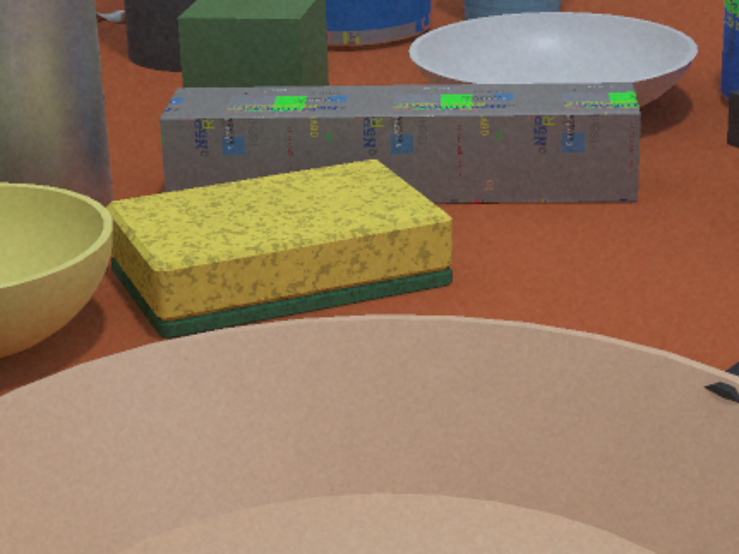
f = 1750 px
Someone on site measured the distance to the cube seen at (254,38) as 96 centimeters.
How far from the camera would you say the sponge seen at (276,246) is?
74 centimeters
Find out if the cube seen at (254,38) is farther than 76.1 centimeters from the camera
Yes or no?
Yes
